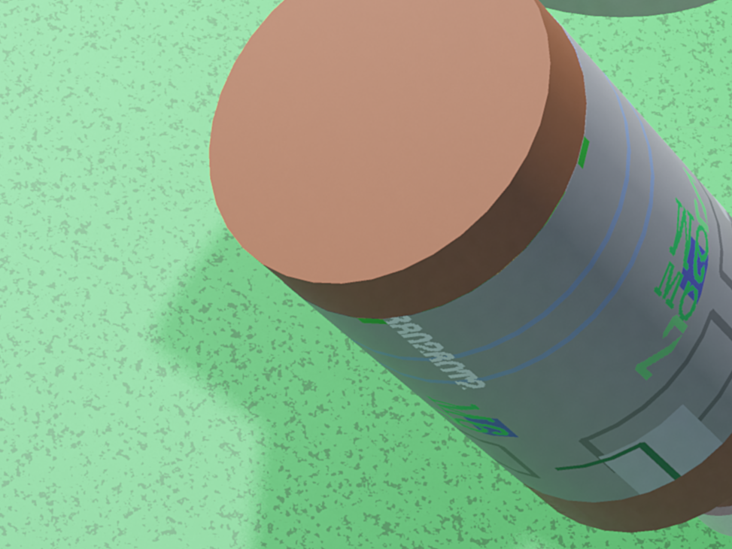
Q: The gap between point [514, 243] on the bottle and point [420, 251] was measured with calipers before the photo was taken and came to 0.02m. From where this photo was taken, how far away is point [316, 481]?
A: 0.997m.
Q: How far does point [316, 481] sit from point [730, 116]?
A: 0.208m.
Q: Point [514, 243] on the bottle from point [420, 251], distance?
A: 0.02m.
